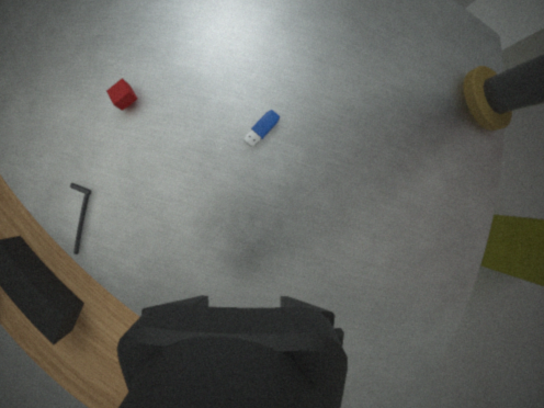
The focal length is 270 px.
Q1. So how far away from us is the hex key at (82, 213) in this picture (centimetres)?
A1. Roughly 23.6 cm from the viewpoint.

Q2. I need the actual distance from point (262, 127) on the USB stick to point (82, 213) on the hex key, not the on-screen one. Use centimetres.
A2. The distance is about 20.9 cm.

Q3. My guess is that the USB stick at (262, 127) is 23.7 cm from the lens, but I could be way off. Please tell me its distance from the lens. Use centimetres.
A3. Maybe 24.4 cm.

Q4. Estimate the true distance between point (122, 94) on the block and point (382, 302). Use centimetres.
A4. Close to 34.9 cm.

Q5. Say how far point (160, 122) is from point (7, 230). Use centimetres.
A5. That's roughly 27 cm.

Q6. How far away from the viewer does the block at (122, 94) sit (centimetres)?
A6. It's about 22 cm away.

